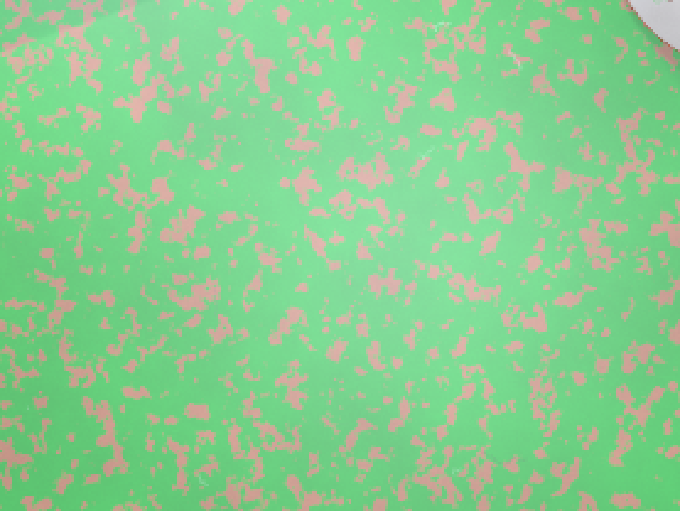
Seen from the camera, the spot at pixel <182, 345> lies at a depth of 0.286 meters.
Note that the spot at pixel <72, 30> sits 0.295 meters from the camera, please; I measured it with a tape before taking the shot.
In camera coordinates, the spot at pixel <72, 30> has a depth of 0.295 meters.
